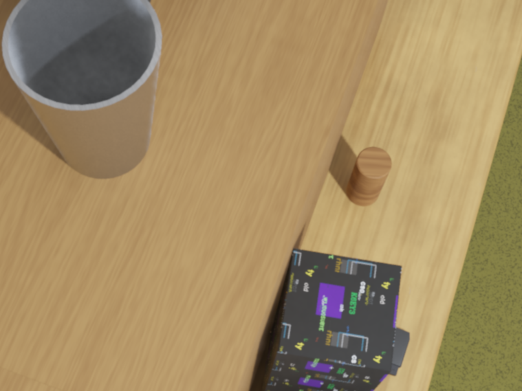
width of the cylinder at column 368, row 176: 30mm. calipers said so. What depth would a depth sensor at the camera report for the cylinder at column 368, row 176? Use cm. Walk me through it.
True size ≈ 3.0 cm (given)
Opposite edges: (353, 170), (384, 183)
Size in the image = sqrt((384 - 353)^2 + (183 - 170)^2) = 34 px
Focal length ≈ 900 px
Distance = focal length * true size / size in the image = 900 * 3.0 / 34 = 79.4 cm
